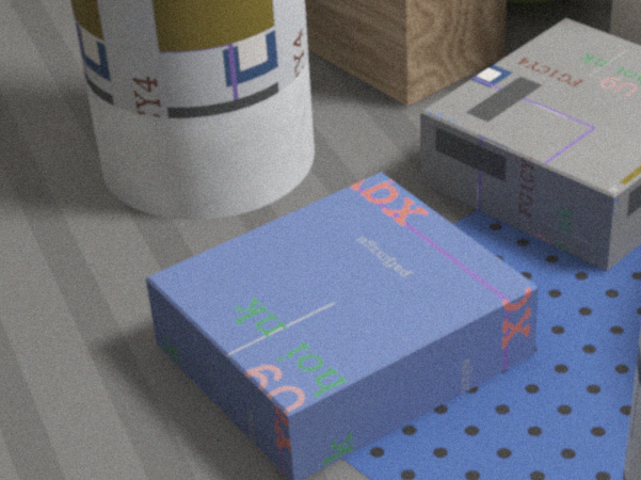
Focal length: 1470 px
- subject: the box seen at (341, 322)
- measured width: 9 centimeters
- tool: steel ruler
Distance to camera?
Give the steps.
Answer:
Actual span ≈ 9.0 cm (given)
Edge pixels: (203, 390), (477, 242)
Span in pixels = sqrt((477 - 203)^2 + (390 - 242)^2) = 311 px
Depth = focal length * actual span / span in pixels = 1470 * 9.0 / 311 = 42.5 cm
